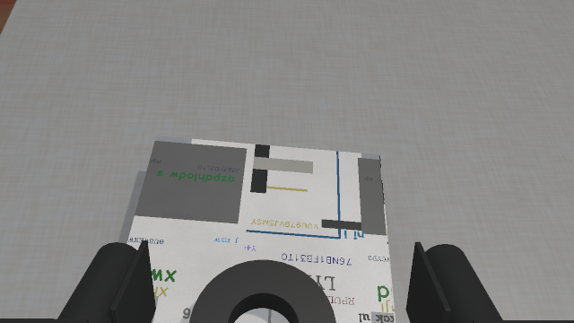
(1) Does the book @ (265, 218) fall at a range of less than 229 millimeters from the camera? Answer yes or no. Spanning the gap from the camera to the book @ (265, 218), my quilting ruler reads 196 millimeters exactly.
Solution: Yes.
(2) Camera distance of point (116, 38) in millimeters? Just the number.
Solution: 290
